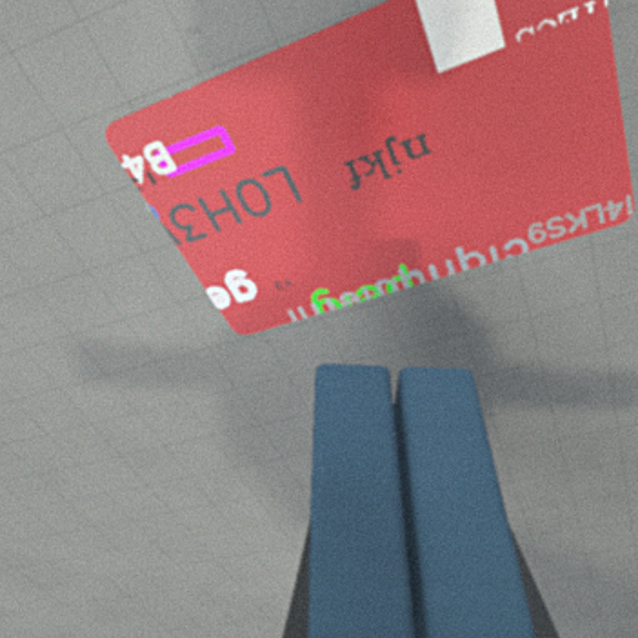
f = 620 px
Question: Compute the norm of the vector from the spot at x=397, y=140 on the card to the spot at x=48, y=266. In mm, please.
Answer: 79 mm

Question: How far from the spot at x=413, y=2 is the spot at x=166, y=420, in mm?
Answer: 116 mm

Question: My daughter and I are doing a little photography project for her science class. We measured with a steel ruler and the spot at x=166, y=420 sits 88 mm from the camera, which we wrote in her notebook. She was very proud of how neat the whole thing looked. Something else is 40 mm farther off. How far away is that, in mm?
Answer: 128 mm

